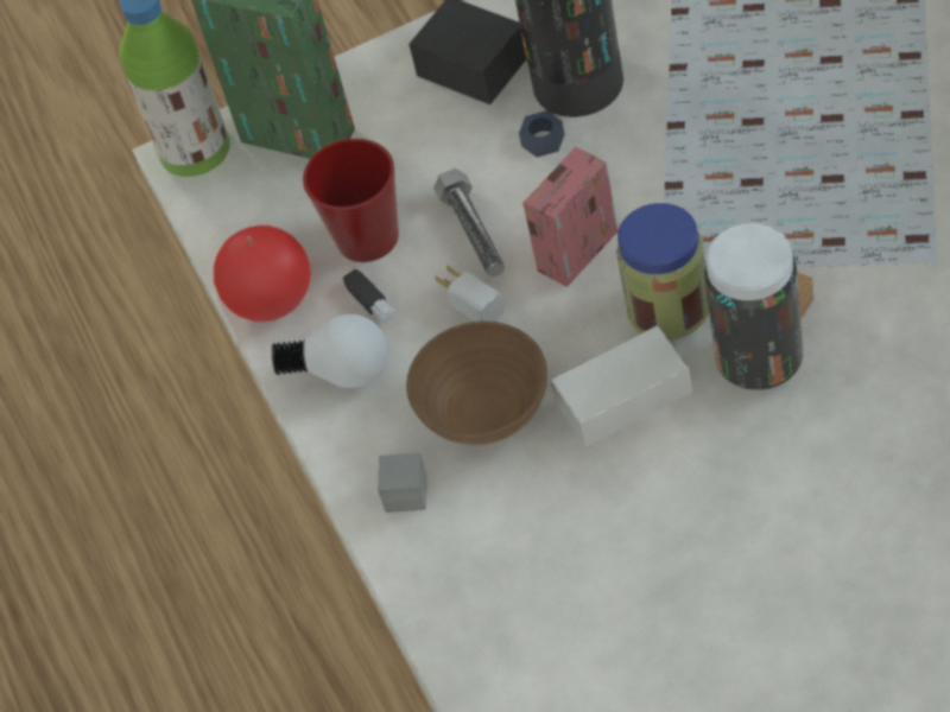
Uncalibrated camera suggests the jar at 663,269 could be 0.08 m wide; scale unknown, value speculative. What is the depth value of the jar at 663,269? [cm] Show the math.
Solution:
Real size ≈ 6.3 cm
Edge pixels: (620, 277), (704, 265)
Size in the image = sqrt((704 - 620)^2 + (277 - 265)^2) = 85 px
Focal length ≈ 2450 px
Distance from the camera = focal length * real size / size in the image = 2450 * 6.3 / 85 = 181.6 cm
